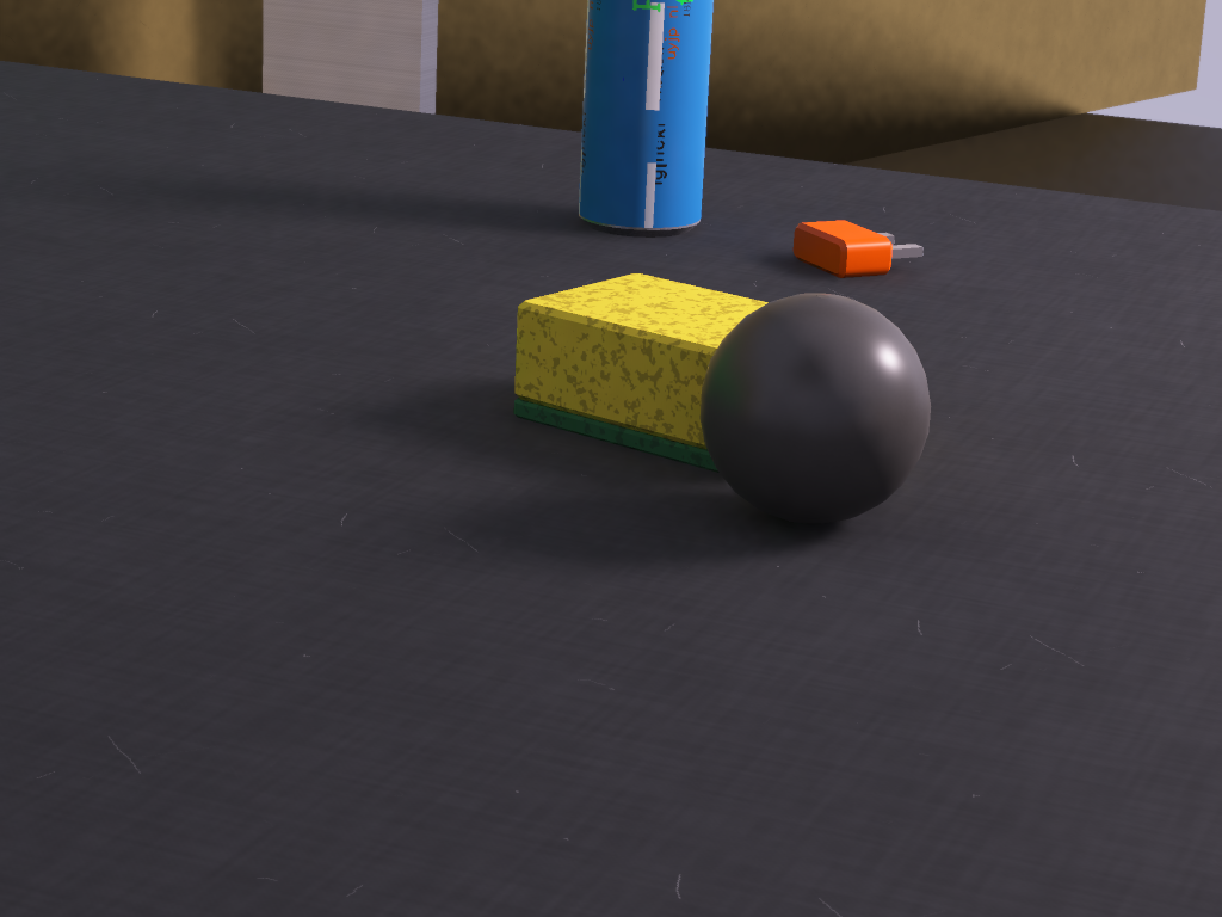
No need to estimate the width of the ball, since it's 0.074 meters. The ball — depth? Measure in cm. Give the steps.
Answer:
Physical size = 7.4 cm, as given
Opposite edges: (701, 408), (930, 408)
Size in the image = 930 − 701 = 229 px
Focal length ≈ 2670 px
Depth = focal length × physical size ÷ size in the image = 2670 × 7.4 ÷ 229 = 86.3 cm
